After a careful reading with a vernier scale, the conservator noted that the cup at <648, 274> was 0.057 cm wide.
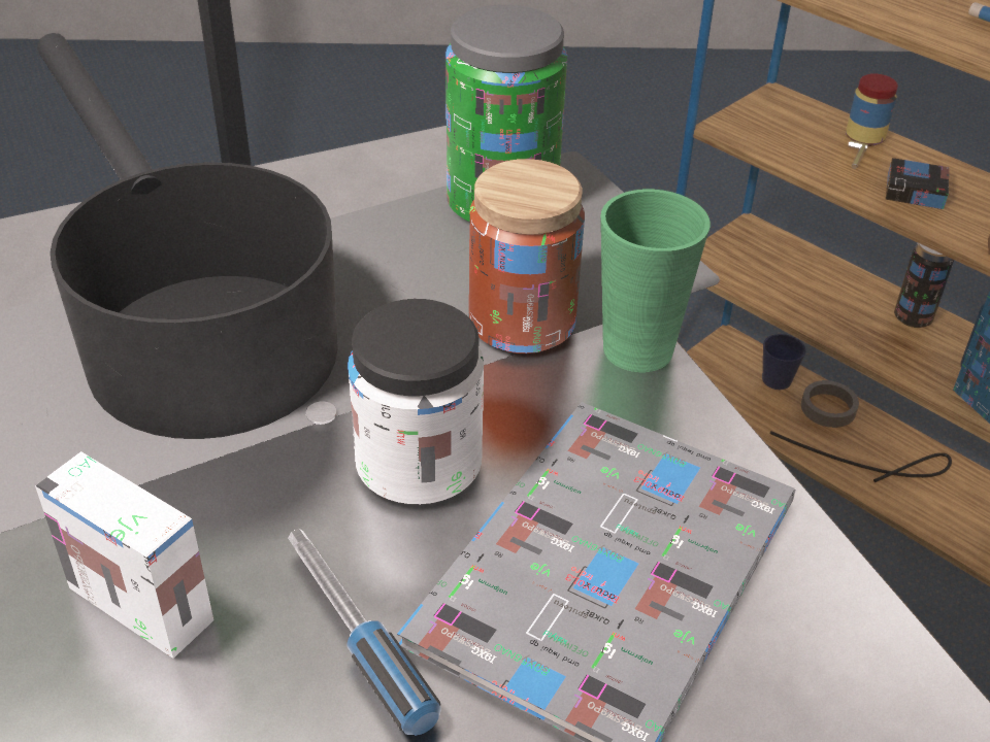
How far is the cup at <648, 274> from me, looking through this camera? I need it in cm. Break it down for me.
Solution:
0.057 cm can't be right, so I'll go by the picture.
Physical size ~ 5.7 cm
Opposite edges: (602, 280), (693, 280)
Apparent size = 693 - 602 = 91 px
Focal length ~ 1210 px
Distance from the camera = focal length * physical size / apparent size = 1210 * 5.7 / 91 = 75.8 cm
